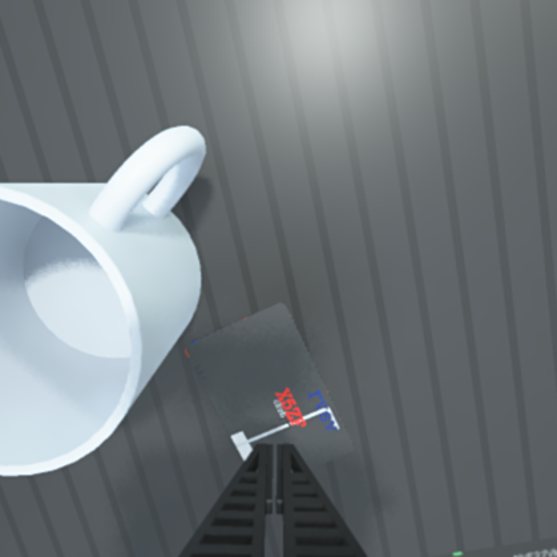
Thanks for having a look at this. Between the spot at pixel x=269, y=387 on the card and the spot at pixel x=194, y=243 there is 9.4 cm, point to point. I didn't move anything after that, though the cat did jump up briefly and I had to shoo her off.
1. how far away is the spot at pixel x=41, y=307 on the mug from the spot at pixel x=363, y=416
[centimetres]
roughly 19.6 cm
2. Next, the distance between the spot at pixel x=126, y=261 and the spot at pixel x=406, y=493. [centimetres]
roughly 22.7 cm
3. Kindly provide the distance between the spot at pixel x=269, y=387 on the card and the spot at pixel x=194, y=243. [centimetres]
9.4 cm
